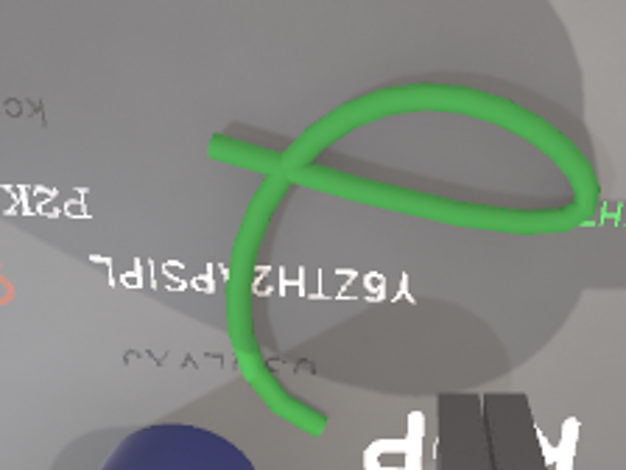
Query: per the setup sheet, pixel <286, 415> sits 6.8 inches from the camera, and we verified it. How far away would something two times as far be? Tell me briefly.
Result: That comes to 13.6 inches.
